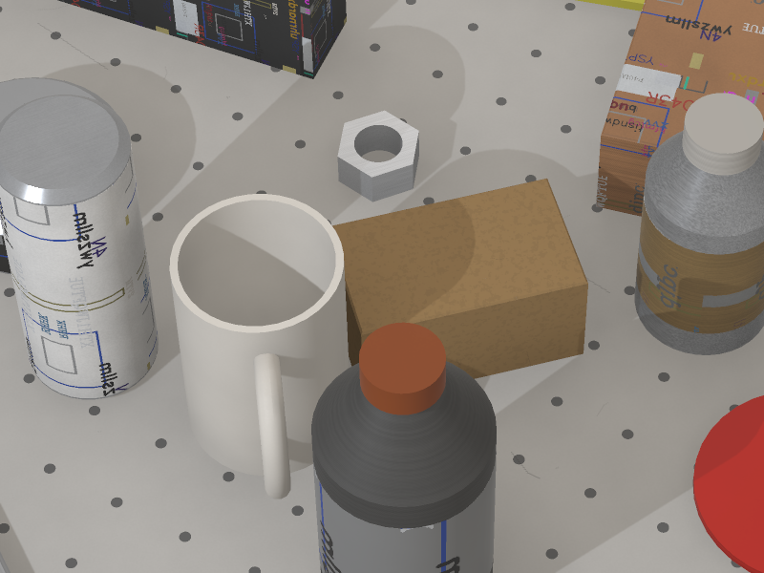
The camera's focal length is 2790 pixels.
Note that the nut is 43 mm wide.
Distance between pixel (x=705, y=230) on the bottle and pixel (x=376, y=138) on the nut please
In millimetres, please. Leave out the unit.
232
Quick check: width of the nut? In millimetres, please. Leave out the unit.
43
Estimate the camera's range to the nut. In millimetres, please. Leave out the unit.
1519
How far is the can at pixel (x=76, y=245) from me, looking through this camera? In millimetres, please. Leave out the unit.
1323
